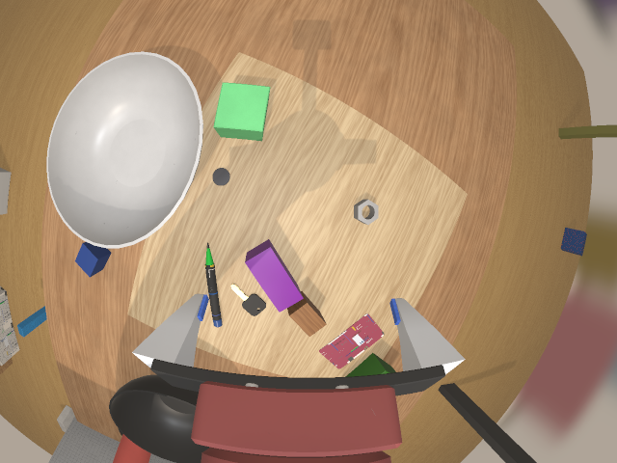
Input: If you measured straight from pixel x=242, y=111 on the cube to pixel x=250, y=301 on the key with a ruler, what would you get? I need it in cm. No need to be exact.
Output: 21 centimeters
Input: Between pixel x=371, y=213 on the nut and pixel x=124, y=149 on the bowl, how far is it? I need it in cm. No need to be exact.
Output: 30 centimeters
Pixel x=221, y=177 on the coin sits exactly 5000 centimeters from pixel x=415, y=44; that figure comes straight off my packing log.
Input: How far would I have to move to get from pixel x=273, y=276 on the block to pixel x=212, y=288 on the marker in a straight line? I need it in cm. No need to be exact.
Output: 8 centimeters
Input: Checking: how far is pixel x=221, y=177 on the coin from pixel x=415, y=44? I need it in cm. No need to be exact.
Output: It looks closer to 33 centimeters, so I'd double-check that 5000 centimeters.
